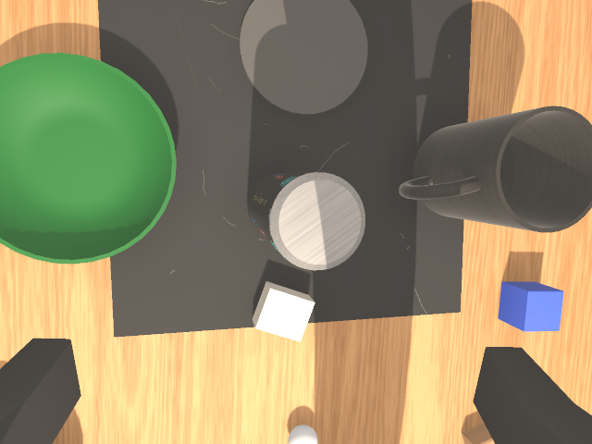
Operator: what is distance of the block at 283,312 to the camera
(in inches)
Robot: 13.7
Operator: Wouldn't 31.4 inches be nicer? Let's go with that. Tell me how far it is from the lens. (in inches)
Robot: 13.7
